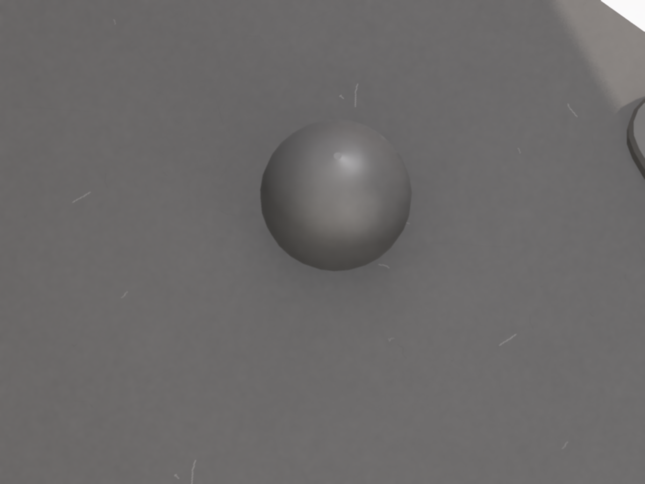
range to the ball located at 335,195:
798 mm
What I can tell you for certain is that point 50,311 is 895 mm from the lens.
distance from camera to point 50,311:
895 mm
